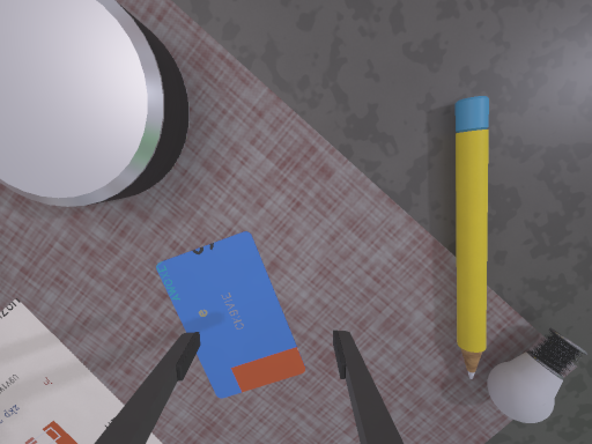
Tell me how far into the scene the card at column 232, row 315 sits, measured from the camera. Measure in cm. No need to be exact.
16 cm.
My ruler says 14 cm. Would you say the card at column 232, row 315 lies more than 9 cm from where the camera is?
Yes.
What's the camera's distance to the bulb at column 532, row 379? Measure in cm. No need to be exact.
12 cm.
